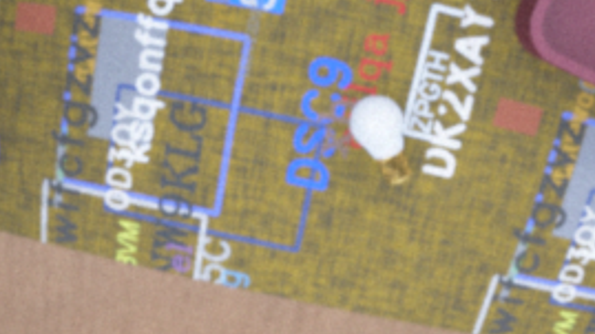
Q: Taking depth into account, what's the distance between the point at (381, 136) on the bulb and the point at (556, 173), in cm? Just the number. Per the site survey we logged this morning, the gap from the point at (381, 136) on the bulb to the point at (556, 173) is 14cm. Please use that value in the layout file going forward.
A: 14
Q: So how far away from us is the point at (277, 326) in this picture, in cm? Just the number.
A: 170.5
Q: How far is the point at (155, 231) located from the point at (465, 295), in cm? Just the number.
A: 24.1
